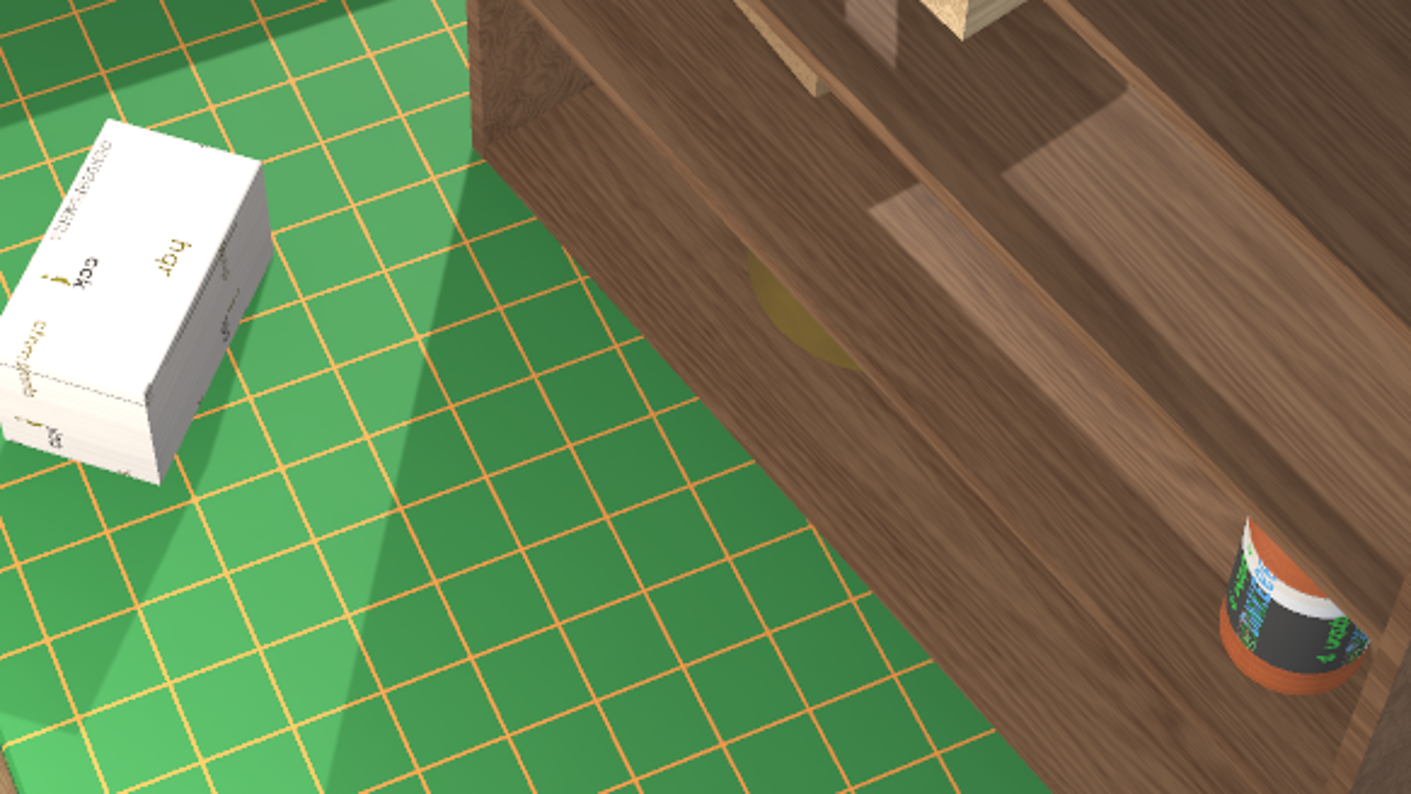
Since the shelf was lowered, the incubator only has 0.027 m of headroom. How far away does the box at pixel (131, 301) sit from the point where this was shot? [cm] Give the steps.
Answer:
Actual size ≈ 13.5 cm
Edges: (53, 454), (204, 145)
Size in the image = √((204 - 53)² + (454 - 145)²) = 344 px
Focal length ≈ 3450 px
Depth = focal length × actual size / size in the image = 3450 × 13.5 / 344 = 135.4 cm
